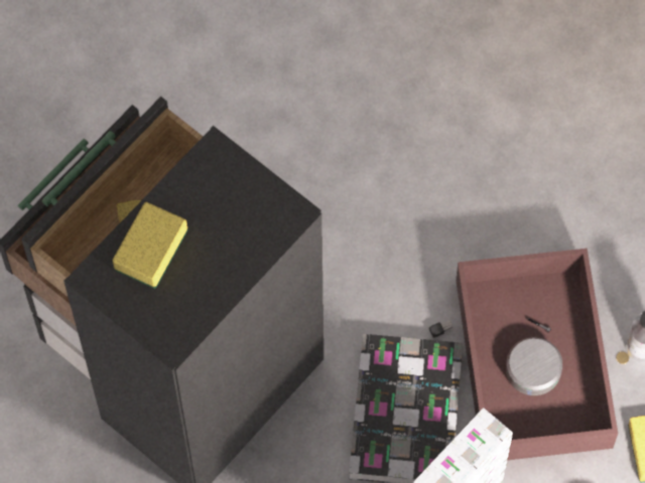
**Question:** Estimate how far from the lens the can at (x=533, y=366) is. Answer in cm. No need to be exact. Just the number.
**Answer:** 386

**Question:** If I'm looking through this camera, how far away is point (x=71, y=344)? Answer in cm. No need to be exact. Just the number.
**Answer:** 370

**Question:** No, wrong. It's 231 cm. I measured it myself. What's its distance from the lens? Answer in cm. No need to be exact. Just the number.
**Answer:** 231

